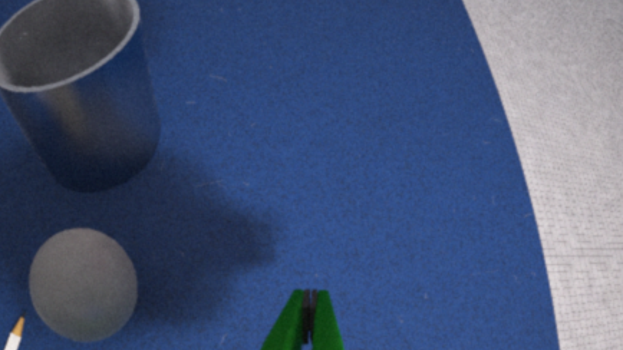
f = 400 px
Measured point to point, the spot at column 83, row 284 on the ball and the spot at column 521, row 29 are 217.5 cm apart.
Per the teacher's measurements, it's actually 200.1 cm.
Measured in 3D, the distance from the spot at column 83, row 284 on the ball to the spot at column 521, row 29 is 200.1 cm.
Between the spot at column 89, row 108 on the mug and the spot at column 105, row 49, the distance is 8 cm.
